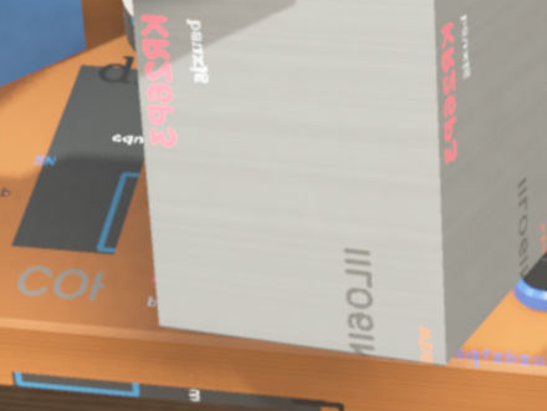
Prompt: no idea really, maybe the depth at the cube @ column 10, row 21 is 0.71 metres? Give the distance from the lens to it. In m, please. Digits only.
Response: 0.653

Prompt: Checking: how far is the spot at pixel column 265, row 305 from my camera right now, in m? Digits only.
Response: 0.403

